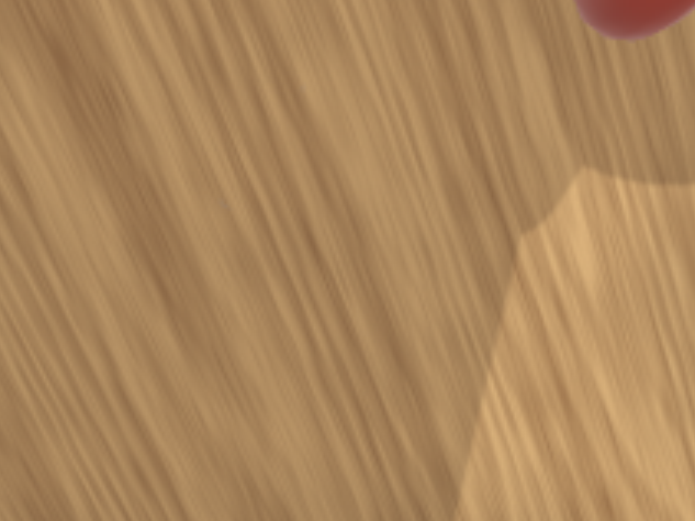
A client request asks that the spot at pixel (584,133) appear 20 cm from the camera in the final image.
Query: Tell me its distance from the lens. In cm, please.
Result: 21.7
